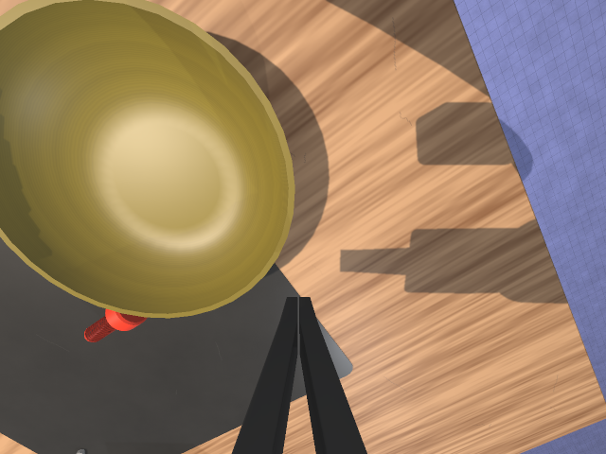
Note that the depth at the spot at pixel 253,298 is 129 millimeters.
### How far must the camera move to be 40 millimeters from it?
It works out to 89 millimeters.

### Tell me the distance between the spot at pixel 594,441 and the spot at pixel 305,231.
1922 millimeters

